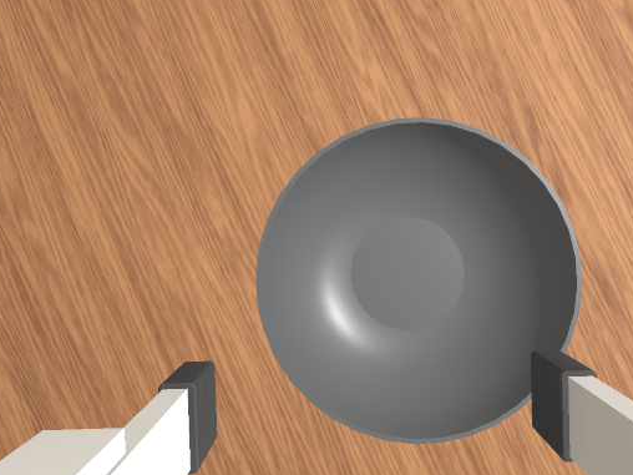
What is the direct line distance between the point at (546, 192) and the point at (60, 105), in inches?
13.3 inches
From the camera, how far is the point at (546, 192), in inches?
11.3 inches
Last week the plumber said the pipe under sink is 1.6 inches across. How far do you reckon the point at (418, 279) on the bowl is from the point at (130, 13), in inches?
11.1 inches
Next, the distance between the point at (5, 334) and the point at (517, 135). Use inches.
15.4 inches
